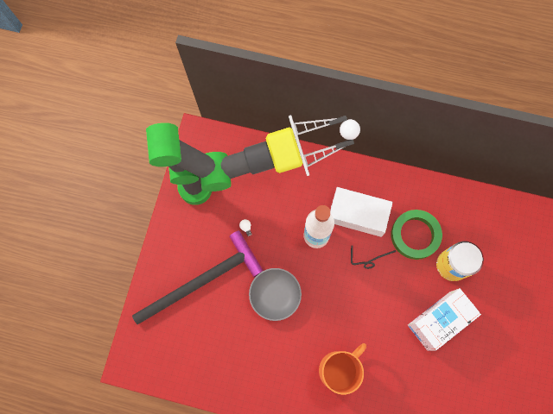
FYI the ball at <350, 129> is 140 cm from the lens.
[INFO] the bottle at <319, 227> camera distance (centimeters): 147
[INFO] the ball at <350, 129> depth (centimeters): 140
